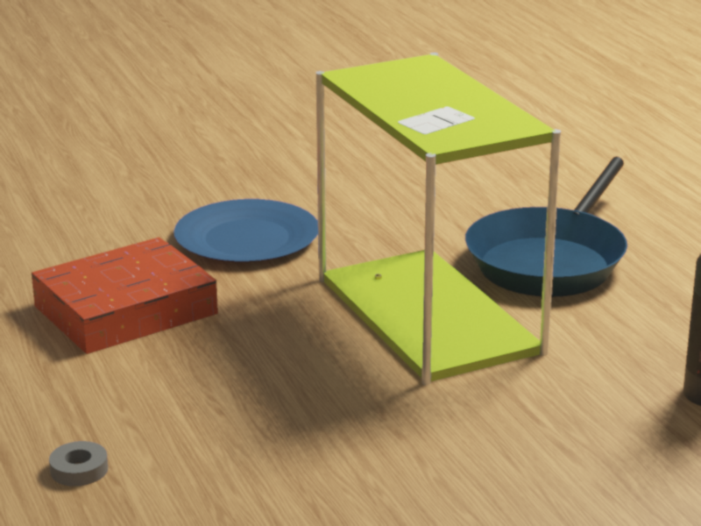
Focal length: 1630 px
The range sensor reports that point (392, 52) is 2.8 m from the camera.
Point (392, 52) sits 2.8 m from the camera.
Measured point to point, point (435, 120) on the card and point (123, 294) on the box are 0.4 m apart.
